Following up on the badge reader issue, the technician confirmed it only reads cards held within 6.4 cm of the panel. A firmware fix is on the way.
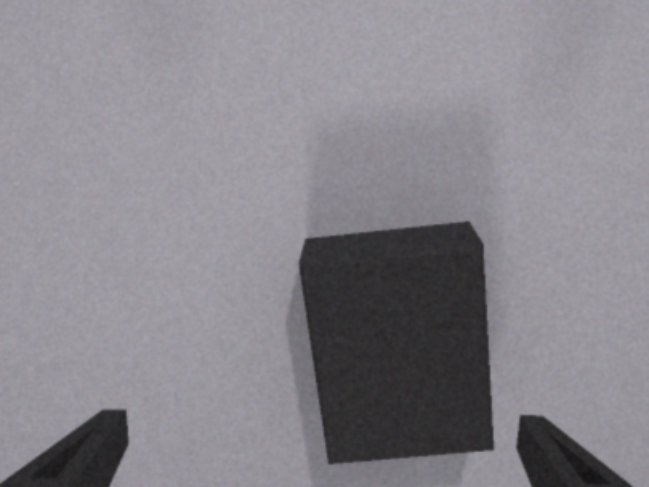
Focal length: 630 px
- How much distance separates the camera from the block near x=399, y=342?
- 14.4 cm.
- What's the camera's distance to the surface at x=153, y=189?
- 15.8 cm.
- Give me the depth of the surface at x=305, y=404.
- 17.4 cm.
